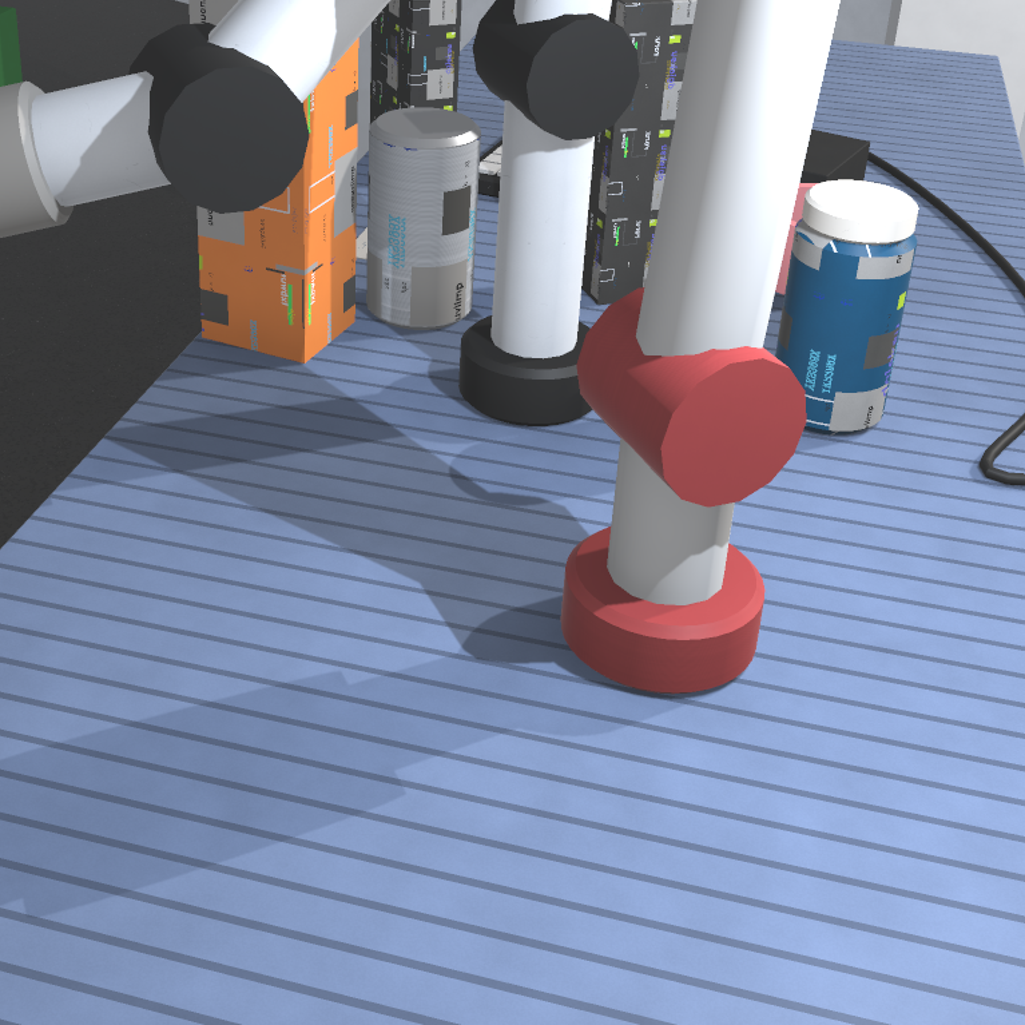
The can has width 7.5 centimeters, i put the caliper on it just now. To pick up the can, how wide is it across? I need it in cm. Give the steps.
Actual size ≈ 7.5 cm (given)
Answer: 7.5 cm
